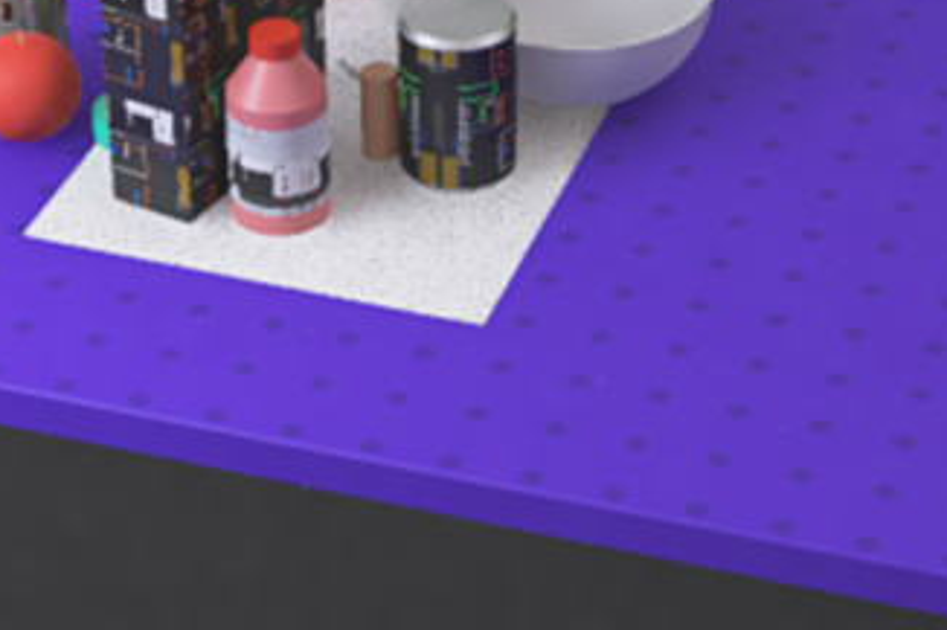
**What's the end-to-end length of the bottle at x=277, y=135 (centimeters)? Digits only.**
14

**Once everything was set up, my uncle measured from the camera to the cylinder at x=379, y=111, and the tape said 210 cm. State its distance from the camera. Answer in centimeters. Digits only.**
210

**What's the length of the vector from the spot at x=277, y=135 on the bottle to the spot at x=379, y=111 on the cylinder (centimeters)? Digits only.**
11

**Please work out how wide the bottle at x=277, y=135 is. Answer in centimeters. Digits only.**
6

